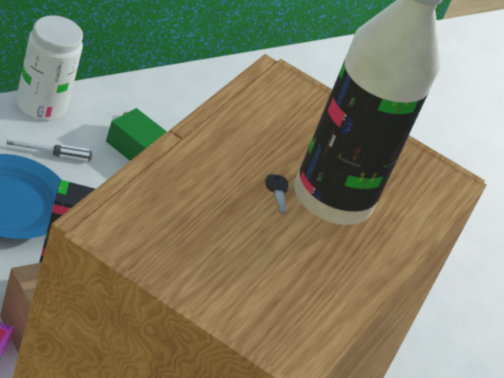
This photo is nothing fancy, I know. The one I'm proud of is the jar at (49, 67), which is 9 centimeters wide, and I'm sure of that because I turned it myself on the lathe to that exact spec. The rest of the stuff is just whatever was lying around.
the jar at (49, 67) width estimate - 9 centimeters
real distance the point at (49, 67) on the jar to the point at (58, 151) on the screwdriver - 14 centimeters
